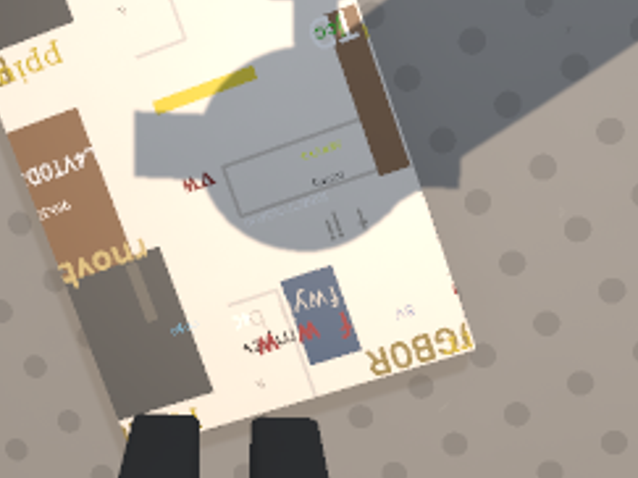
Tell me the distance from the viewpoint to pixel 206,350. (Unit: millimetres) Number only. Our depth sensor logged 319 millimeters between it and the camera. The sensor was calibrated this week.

319

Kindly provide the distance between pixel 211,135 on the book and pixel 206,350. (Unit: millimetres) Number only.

69

